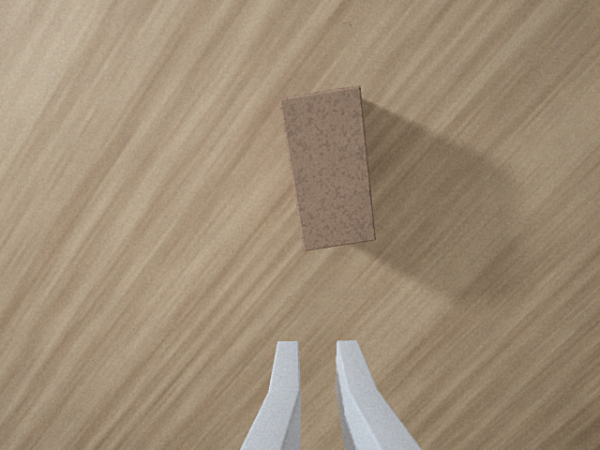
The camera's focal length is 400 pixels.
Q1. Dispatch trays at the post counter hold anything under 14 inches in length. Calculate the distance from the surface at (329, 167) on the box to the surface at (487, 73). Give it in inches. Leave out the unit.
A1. 4.5

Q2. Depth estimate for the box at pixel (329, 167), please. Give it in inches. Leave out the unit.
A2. 6.6

